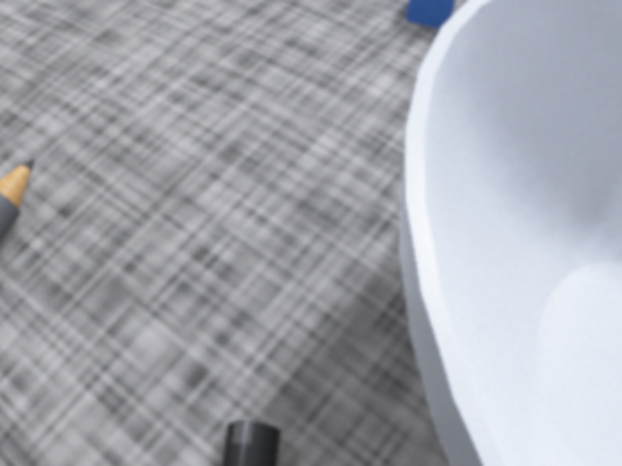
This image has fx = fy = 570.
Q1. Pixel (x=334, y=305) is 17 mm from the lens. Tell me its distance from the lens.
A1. I think there's been a mix-up: it looks like 16.7 cm, not 17 mm.

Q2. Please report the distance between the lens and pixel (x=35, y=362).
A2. about 15.1 cm

